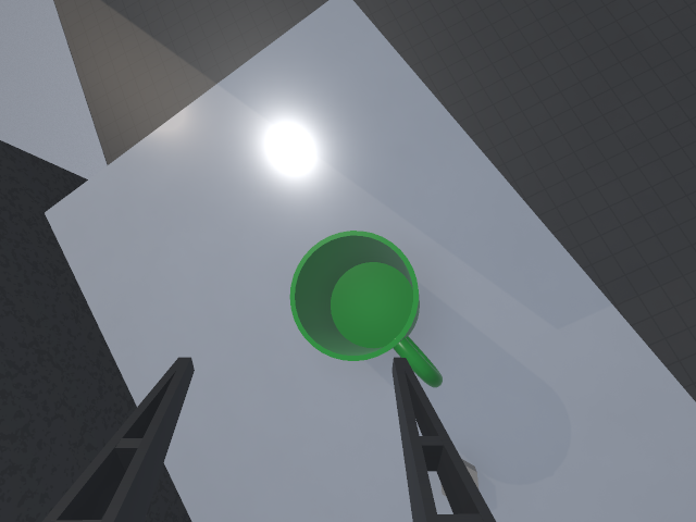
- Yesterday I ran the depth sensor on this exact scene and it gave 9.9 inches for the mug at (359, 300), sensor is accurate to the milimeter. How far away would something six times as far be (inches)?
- 59.4 inches
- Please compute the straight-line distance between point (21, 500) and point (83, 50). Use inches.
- 16.1 inches
